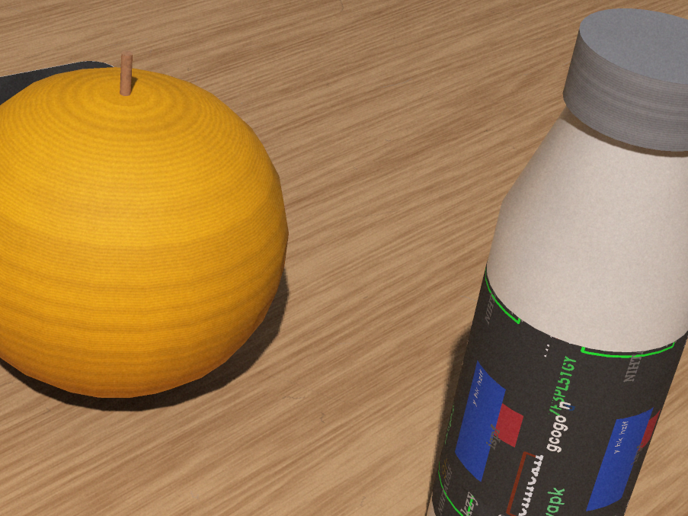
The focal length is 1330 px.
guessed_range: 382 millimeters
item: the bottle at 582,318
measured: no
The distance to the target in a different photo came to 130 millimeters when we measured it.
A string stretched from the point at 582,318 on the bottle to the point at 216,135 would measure 104 millimeters.
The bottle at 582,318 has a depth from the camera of 245 millimeters.
